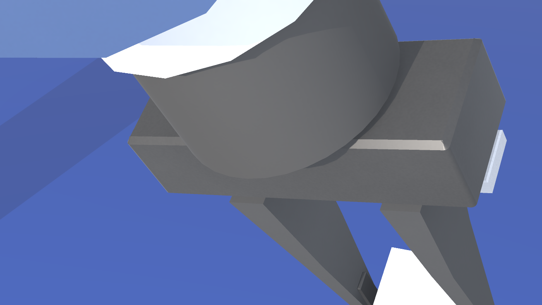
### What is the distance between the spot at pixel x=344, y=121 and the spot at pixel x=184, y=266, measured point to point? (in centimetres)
~55.2cm.

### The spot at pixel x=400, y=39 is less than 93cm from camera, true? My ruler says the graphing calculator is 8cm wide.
No.

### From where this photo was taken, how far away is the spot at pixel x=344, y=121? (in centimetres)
~27.5cm.

